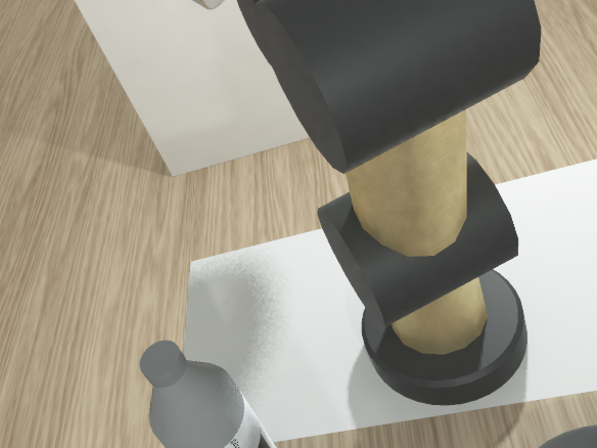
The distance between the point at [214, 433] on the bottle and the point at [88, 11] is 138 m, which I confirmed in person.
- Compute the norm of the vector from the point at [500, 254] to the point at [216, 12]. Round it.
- About 129cm apart.
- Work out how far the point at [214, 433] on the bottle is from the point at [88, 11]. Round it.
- About 138cm, going by the photo. Is 138 m a typo?
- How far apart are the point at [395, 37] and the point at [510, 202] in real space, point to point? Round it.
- Just about 45cm.
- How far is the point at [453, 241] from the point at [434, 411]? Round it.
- It's about 17cm.
